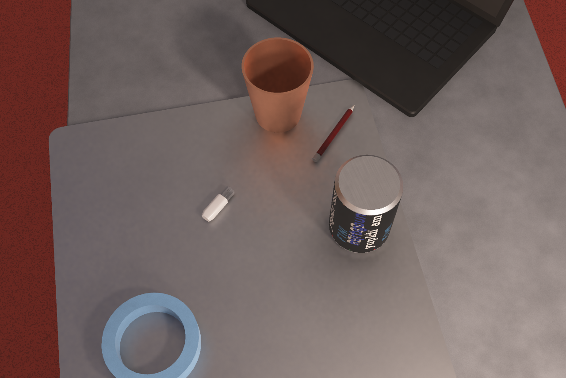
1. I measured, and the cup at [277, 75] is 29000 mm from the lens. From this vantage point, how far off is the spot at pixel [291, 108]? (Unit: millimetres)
About 835 mm.
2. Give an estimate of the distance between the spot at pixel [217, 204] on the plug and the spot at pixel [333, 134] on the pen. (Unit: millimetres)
About 177 mm.
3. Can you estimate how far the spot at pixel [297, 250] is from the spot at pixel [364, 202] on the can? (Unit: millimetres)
About 130 mm.
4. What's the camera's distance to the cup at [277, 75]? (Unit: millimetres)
It looks closer to 886 mm, so I'd double-check that 29000 mm.
